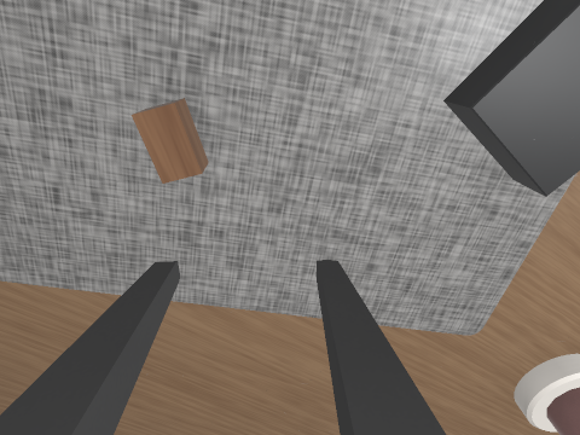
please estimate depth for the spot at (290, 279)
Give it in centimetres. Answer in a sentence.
The camera is 25.6cm from the spot at (290, 279).
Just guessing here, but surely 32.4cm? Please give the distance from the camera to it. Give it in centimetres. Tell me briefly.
25.6cm, roughly.
